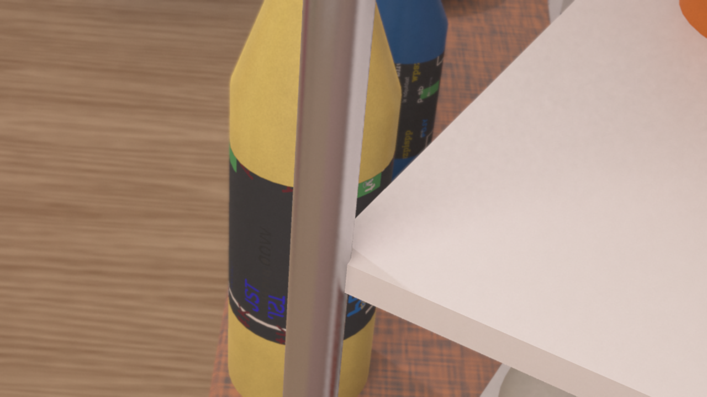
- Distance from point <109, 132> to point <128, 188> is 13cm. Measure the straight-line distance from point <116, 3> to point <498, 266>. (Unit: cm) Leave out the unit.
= 159.3
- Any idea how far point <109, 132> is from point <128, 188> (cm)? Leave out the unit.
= 13
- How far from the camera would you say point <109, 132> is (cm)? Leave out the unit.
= 140.1
